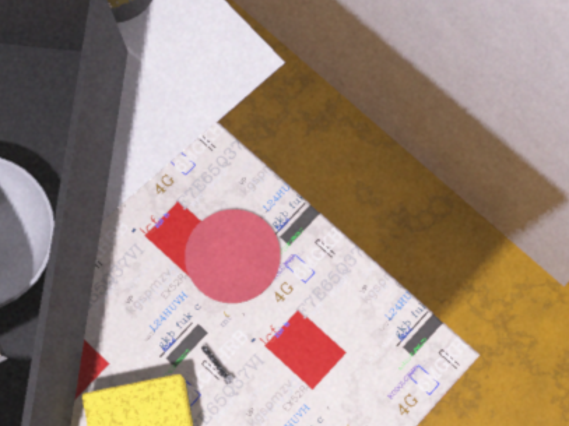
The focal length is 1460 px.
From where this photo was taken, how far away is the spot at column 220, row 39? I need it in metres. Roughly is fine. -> about 1.4 m
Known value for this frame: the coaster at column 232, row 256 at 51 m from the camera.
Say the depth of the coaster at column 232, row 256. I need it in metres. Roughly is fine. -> It looks closer to 1.3 m, so I'd double-check that 51 m.
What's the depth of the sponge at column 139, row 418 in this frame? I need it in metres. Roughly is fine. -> about 1.3 m
